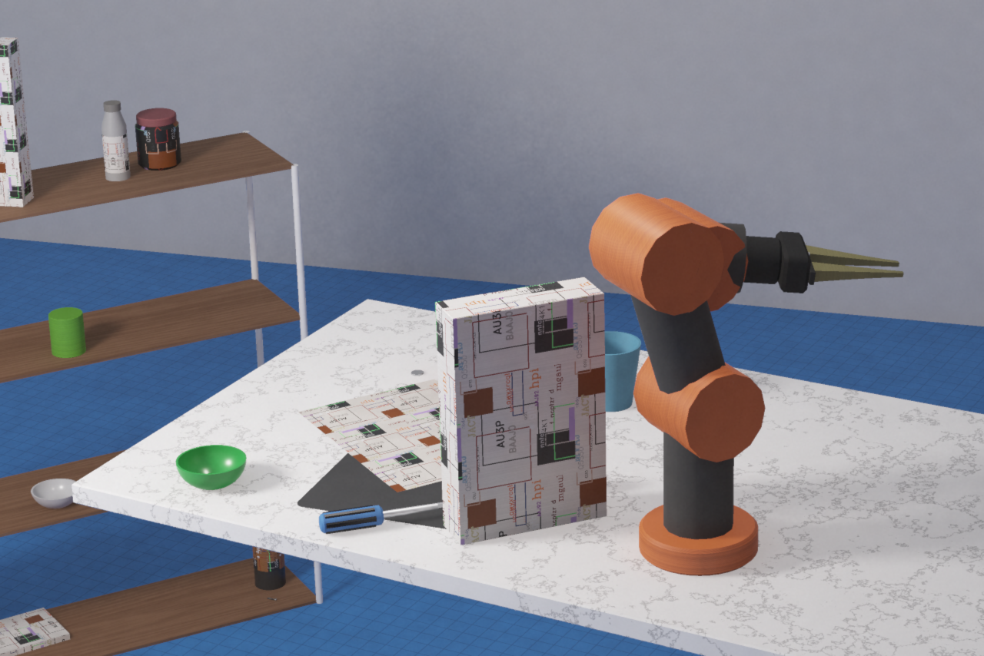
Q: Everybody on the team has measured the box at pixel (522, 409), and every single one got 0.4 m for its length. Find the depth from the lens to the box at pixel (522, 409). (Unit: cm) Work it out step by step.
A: Real span ≈ 40.0 cm (from the question)
Edges: (519, 288), (528, 531)
Span in the image = √((528 - 519)² + (531 - 288)²) = 243 px
Focal length ≈ 2680 px
Depth = focal length · real span / span in the image = 2680 · 40.0 / 243 = 441.2 cm
